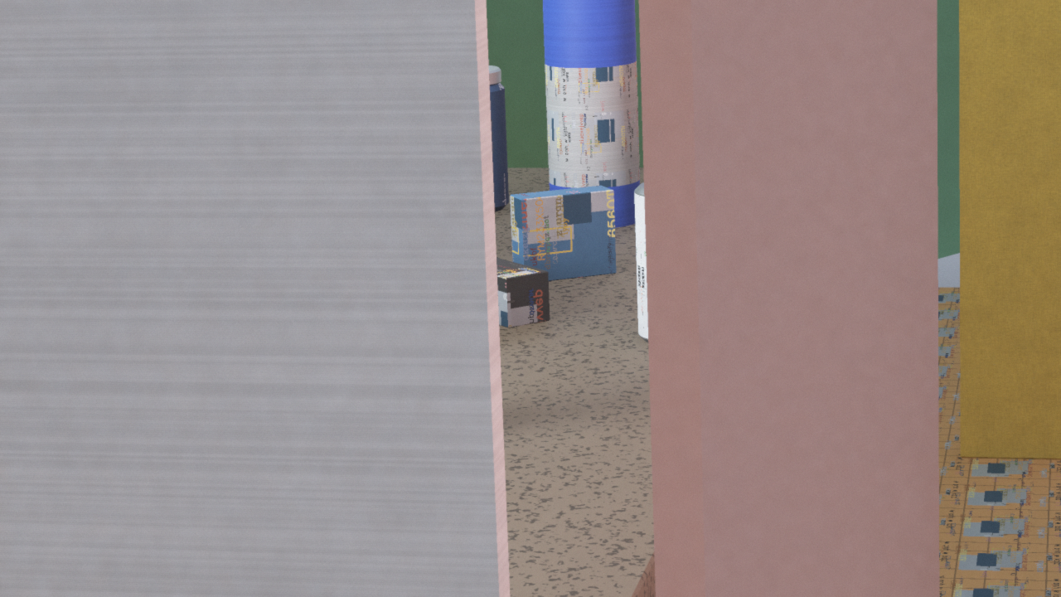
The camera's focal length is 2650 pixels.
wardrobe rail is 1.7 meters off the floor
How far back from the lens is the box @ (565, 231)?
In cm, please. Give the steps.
Real size ≈ 9.2 cm
Endpoints: (511, 235), (614, 231)
Size in pixels = √((614 − 511)² + (235 − 231)²) = 103 px
Depth = focal length × real size / size in pixels = 2650 × 9.2 / 103 = 236.7 cm
